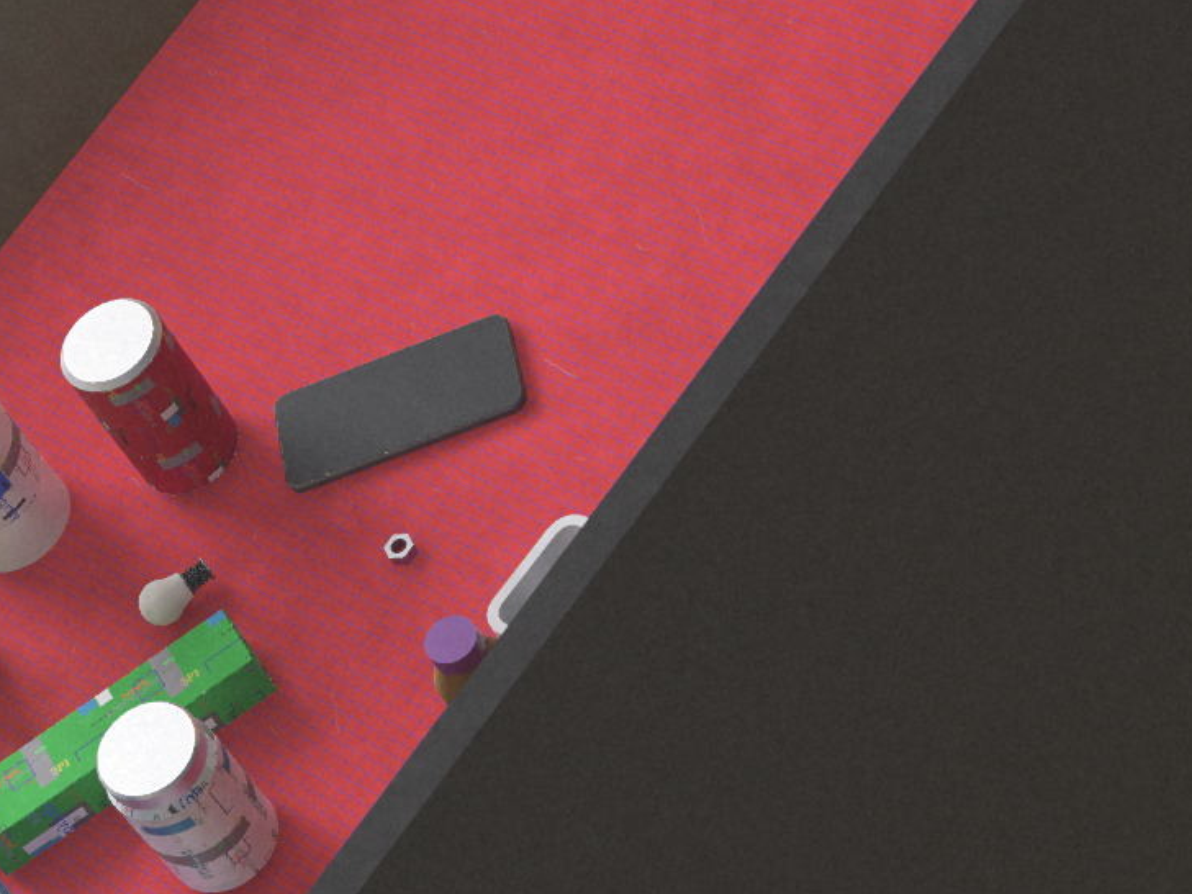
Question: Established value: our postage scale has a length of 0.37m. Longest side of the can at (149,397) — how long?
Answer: The overall length of the can at (149,397) works out to 0.13m.

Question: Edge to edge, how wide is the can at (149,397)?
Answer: Width-wise, the can at (149,397) comes in at 0.06m.

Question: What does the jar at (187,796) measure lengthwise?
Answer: The true length of the jar at (187,796), not its pixel size, is 0.12m.

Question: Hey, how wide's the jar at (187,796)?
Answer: The jar at (187,796) measures 0.07m across.

